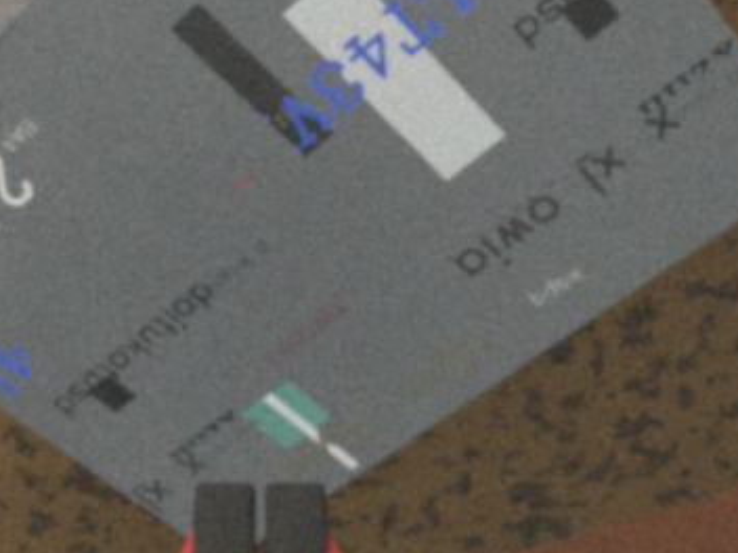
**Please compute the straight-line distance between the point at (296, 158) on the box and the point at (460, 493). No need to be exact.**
25cm.

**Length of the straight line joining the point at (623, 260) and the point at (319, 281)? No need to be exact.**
9cm.

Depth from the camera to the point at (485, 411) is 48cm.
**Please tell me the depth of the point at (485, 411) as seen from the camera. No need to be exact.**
48cm.

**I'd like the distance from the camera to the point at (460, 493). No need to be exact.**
51cm.

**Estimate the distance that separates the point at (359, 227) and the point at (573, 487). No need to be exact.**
22cm.

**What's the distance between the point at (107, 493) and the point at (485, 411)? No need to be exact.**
16cm.

